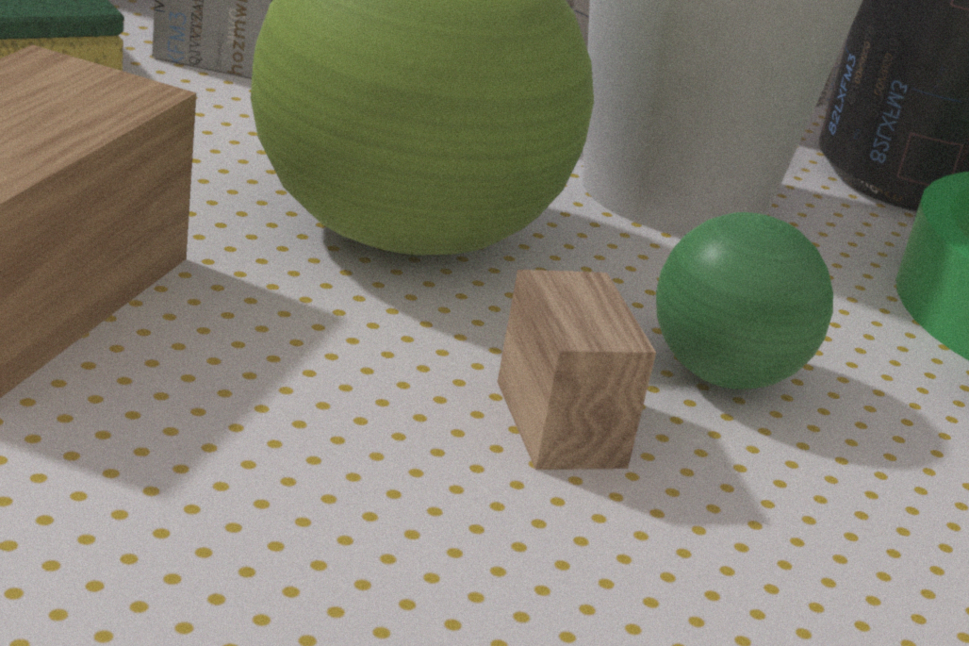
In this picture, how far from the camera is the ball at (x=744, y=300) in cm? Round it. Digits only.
32
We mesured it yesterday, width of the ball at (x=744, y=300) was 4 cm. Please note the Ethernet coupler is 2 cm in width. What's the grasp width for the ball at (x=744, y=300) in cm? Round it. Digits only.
4
